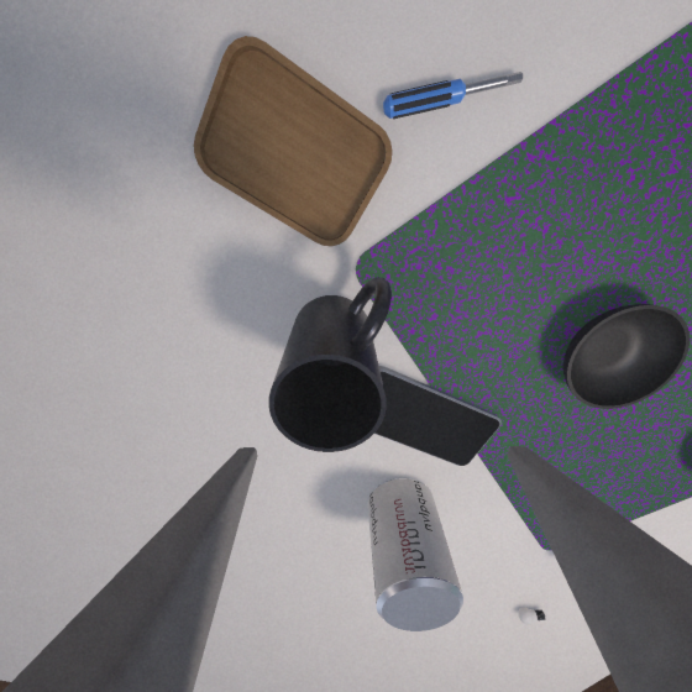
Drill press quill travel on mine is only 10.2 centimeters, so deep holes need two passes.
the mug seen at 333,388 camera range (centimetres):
26.2
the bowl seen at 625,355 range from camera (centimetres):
29.6
